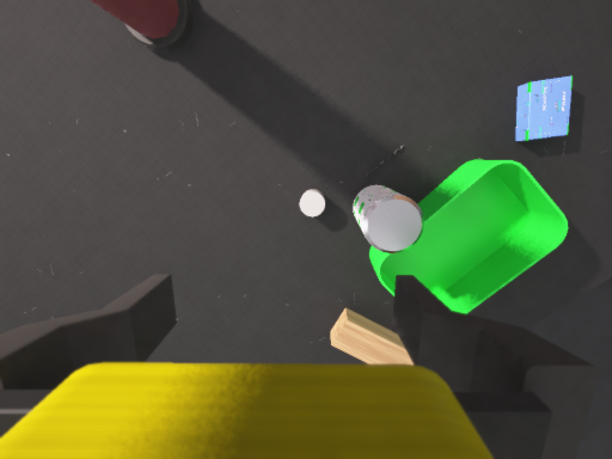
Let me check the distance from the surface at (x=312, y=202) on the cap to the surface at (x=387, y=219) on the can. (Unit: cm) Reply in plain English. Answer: Looks like 12.6cm.
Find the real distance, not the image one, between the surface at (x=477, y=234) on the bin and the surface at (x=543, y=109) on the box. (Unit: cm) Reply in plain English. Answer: Around 17.8cm, point to point.
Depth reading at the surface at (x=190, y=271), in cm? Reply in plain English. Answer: Approximately 47.3cm.
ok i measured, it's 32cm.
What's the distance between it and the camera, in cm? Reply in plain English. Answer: The answer is 32cm.
